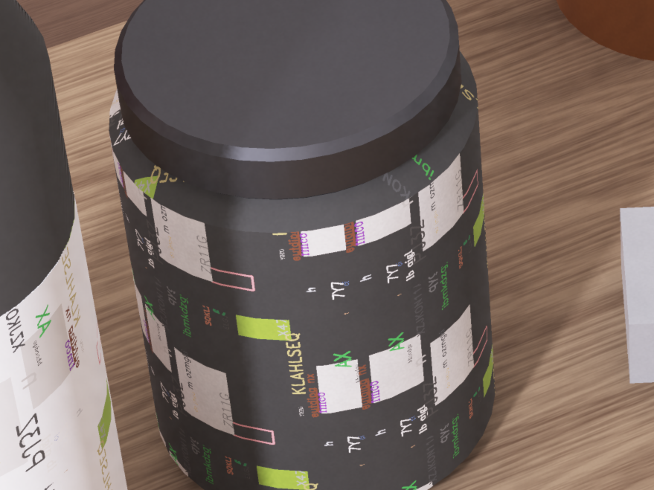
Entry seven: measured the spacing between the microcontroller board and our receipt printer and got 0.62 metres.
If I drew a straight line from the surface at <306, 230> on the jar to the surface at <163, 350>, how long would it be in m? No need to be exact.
0.07 metres

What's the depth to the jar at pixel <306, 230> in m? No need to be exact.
0.69 metres

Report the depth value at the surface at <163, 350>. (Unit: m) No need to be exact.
0.74 metres

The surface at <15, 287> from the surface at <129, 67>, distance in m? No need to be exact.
0.11 metres

